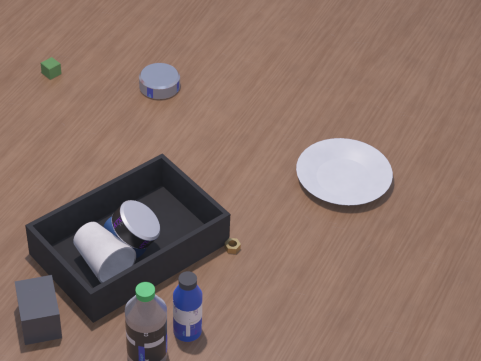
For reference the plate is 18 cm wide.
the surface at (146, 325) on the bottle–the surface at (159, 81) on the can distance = 69 cm
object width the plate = 18 cm
